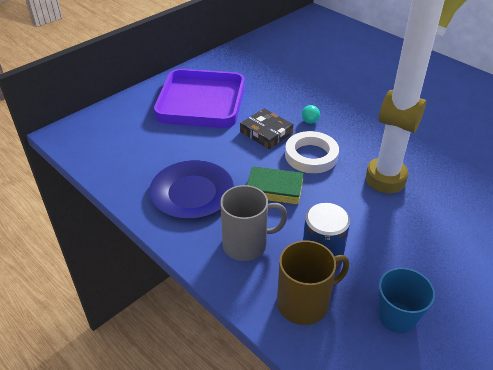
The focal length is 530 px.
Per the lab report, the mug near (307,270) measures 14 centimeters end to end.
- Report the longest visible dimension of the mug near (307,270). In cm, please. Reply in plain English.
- The overall length of the mug near (307,270) works out to 14 centimeters.
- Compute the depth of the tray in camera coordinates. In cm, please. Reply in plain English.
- The range from the camera to the tray is 137.4 centimeters.
